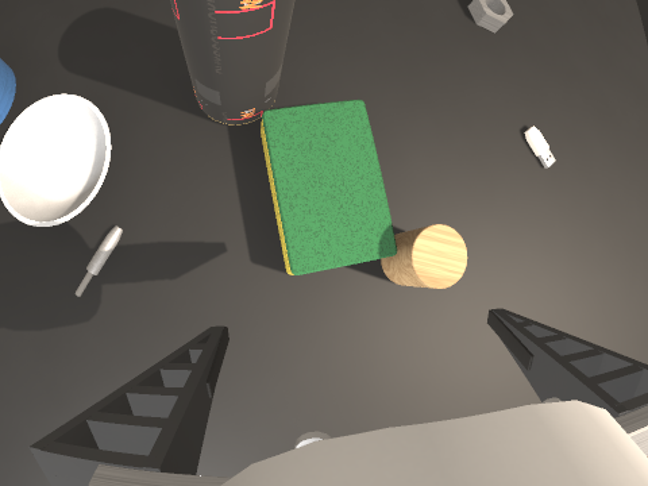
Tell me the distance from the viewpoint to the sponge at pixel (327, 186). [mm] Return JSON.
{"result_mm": 212}
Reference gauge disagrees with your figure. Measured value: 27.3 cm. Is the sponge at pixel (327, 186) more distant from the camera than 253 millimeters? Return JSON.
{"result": true}
